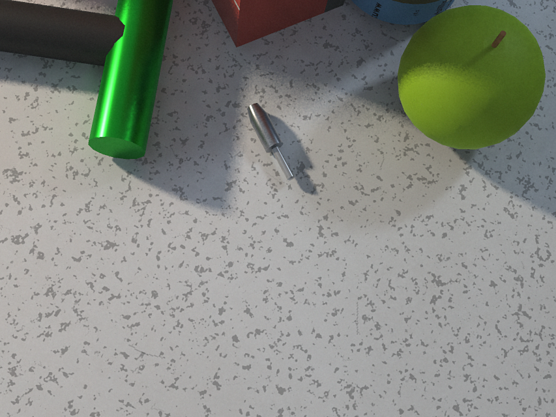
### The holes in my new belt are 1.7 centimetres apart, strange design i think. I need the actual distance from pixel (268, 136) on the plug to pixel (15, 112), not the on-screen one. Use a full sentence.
Going straight from pixel (268, 136) on the plug to pixel (15, 112) covers 12.5 centimetres.

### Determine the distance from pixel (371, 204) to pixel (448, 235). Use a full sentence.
Taking depth into account, pixel (371, 204) and pixel (448, 235) are 4.1 centimetres apart.

